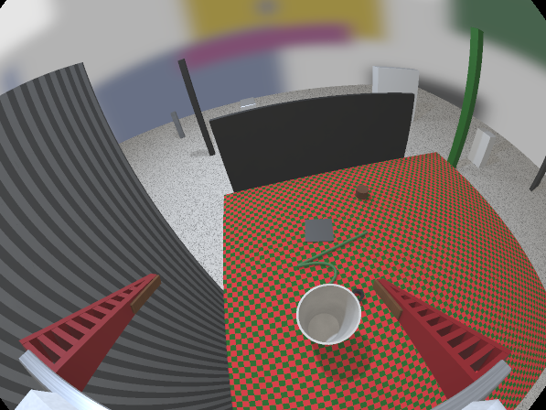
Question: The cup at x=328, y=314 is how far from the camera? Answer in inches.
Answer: 13.2 inches

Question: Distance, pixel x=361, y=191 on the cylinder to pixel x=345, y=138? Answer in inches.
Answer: 14.2 inches

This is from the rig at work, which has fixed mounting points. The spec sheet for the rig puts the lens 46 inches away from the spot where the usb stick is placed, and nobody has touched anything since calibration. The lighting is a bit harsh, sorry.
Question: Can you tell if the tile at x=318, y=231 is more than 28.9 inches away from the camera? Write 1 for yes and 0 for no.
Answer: 0

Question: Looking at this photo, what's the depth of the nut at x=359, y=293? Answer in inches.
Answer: 13.7 inches

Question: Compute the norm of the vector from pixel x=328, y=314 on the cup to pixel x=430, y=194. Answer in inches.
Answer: 18.3 inches

